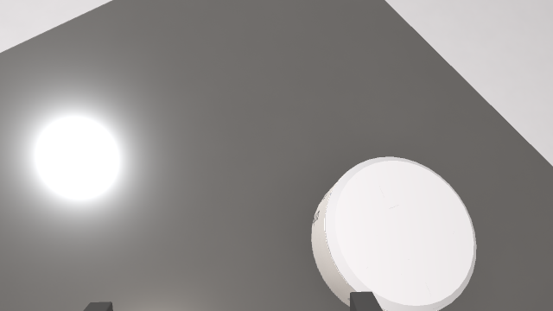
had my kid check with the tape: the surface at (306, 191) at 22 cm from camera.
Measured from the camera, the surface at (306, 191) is 22 cm away.
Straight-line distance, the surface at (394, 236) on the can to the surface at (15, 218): 15.2 cm.
